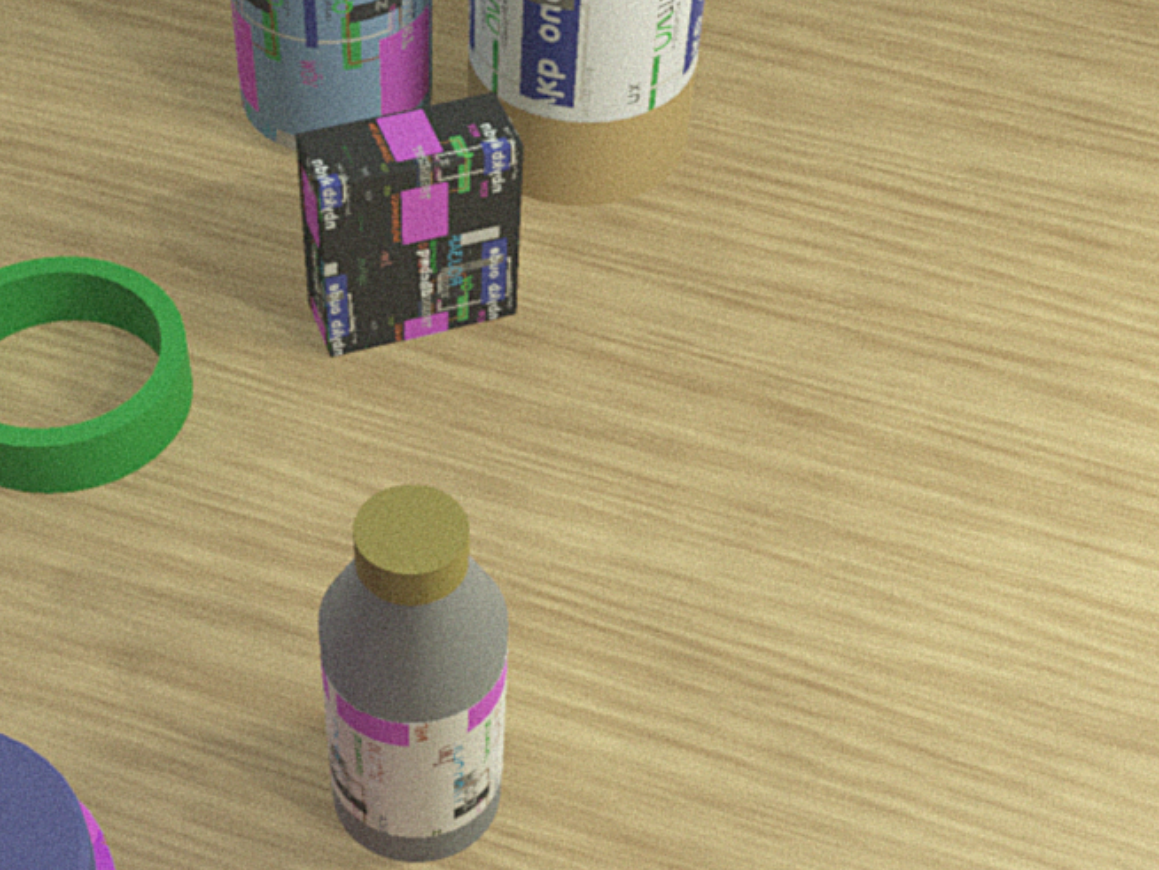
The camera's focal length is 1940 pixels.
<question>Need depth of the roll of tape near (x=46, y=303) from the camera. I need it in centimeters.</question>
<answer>70.7 centimetres</answer>
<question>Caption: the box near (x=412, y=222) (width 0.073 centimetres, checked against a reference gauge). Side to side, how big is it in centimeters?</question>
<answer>It looks closer to 7.6 centimetres, so I'd double-check that 0.073 centimetres.</answer>
